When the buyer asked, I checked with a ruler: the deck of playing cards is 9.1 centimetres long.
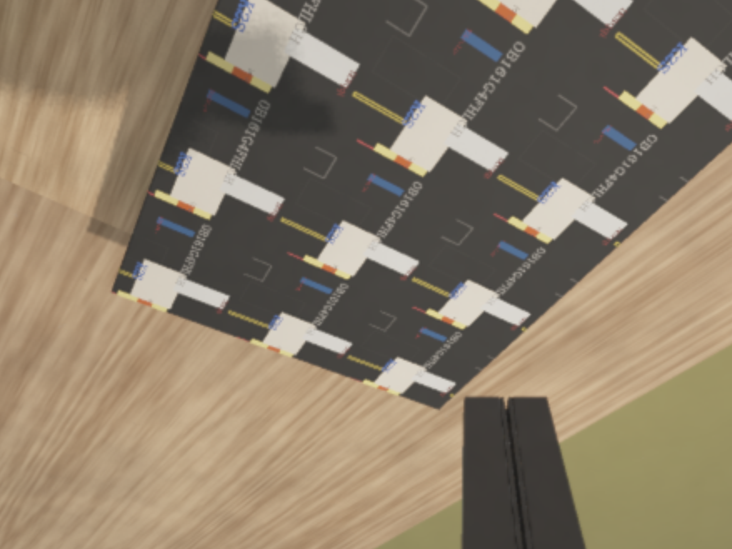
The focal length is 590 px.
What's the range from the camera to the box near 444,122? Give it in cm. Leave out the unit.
20.2
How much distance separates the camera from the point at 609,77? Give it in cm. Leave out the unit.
18.7
